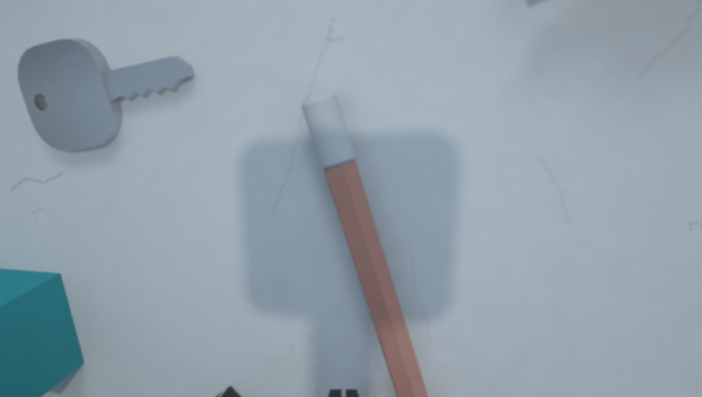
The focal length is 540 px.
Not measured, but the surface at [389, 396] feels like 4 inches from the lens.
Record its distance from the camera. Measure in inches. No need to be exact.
5

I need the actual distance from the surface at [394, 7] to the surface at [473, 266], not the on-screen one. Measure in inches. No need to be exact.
2

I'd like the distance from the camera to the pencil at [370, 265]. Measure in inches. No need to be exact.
4

